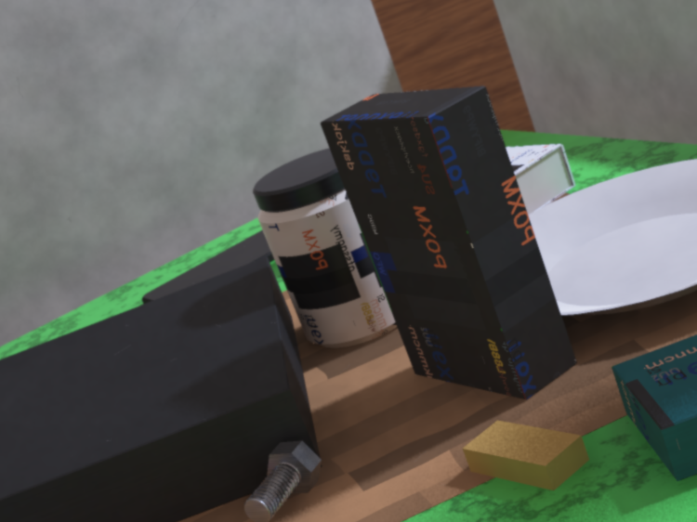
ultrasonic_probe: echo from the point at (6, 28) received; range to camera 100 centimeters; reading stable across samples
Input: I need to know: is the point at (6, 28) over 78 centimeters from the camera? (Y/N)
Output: Y
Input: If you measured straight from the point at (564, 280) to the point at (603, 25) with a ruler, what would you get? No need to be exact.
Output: ~38 centimeters
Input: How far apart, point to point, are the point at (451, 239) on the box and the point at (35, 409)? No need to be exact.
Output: ~25 centimeters
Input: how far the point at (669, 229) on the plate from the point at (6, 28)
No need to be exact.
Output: ~56 centimeters
